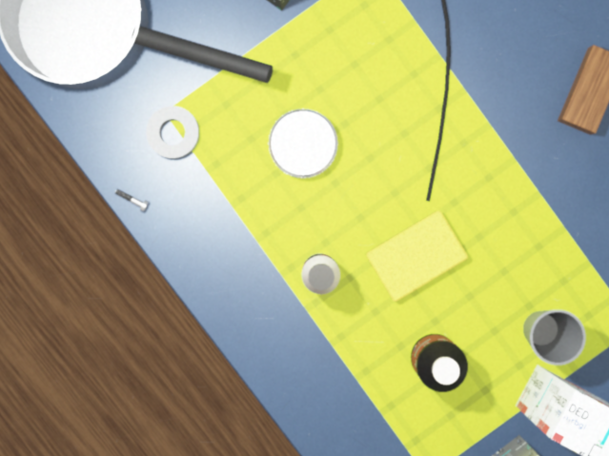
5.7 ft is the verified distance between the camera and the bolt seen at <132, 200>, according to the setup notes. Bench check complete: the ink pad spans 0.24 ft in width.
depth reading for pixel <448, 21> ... 5.7 ft
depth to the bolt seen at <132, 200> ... 5.7 ft
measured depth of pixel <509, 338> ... 5.7 ft
